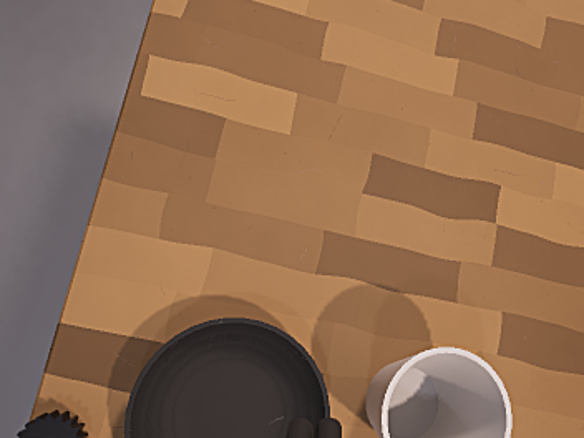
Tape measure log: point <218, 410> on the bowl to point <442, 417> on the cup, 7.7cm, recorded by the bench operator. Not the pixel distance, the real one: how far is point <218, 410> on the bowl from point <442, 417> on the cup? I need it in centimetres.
7.7cm
